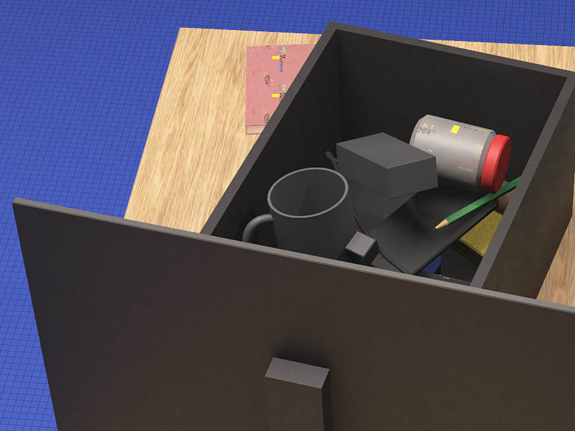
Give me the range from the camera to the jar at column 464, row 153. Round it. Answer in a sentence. The jar at column 464, row 153 sits 2.2 m from the camera.
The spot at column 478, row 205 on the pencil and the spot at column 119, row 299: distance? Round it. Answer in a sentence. Taking depth into account, the spot at column 478, row 205 on the pencil and the spot at column 119, row 299 are 0.5 m apart.
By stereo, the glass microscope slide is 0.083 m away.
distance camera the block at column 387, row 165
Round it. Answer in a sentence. The distance from the camera to the block at column 387, row 165 is 2.1 m.
